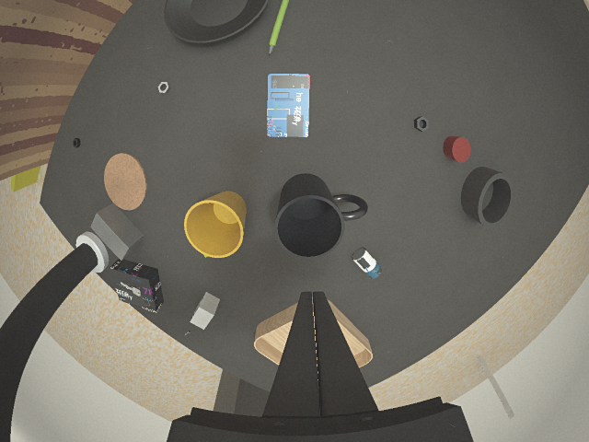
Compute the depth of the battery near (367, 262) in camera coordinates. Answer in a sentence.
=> The camera sees the battery near (367, 262) at a depth of 13.4 inches.
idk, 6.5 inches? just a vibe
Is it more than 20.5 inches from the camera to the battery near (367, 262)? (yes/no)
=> no
